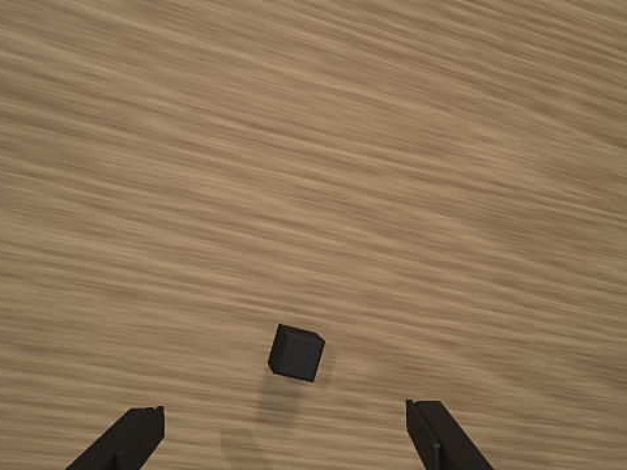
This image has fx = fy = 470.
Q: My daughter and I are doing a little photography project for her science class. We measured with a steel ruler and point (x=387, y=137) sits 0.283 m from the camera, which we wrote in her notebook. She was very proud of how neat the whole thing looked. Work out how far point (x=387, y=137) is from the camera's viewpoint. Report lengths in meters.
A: 0.283 m
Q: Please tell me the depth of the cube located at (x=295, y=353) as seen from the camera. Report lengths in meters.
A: 0.25 m
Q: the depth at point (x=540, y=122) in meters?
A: 0.309 m
